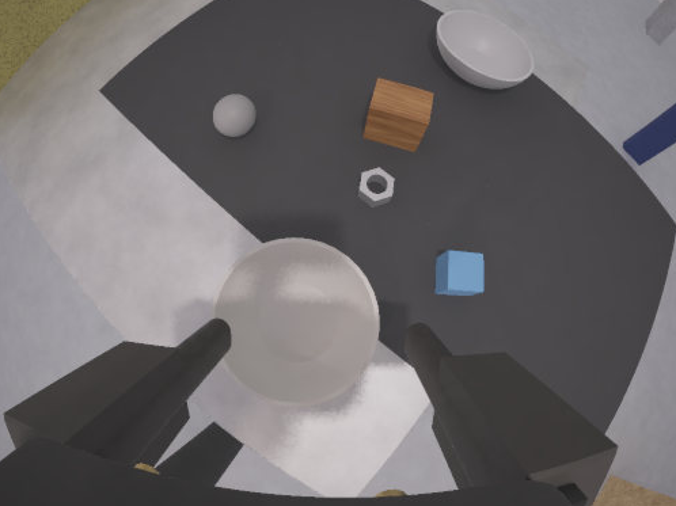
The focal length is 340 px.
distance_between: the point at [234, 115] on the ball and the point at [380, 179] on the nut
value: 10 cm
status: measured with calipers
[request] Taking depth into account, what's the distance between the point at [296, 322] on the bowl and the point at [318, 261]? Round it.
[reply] ~4 cm
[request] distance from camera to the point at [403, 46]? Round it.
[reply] ~24 cm
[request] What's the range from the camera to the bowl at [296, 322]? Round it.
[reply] ~19 cm
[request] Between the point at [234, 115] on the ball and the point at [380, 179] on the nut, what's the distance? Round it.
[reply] 10 cm
